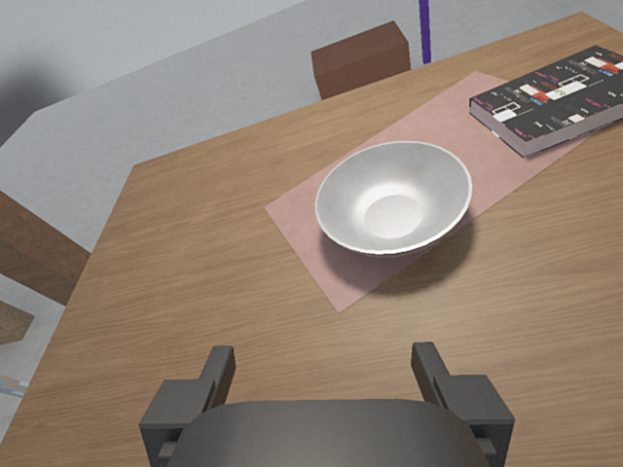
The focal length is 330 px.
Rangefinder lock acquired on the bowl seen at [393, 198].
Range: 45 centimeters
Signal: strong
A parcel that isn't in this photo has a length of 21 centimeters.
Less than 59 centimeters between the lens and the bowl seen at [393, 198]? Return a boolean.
true
